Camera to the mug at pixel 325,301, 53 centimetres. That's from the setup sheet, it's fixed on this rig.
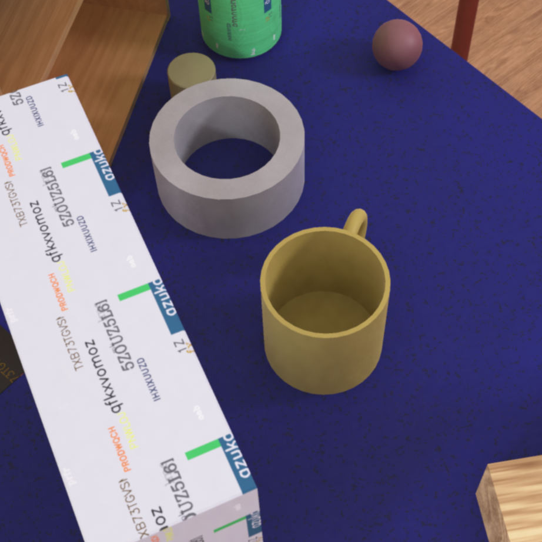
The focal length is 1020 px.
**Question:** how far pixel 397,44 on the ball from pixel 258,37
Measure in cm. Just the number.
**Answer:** 8.2

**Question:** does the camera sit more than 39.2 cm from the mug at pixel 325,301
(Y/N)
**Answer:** Y

